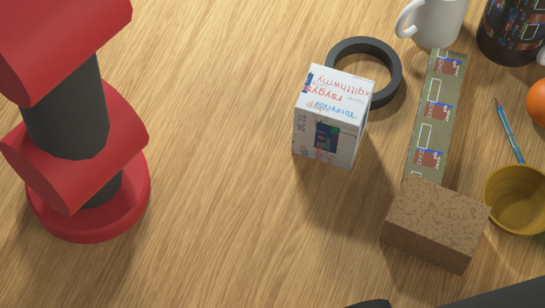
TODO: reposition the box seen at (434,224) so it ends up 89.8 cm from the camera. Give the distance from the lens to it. about 106.8 cm
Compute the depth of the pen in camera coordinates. about 118.6 cm
